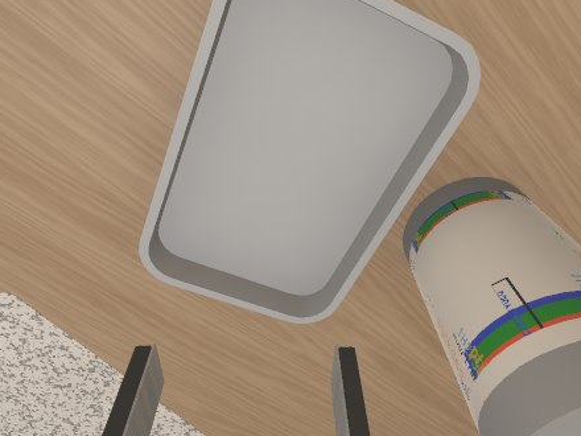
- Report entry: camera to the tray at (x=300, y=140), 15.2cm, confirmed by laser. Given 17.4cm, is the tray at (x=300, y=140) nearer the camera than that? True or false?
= True
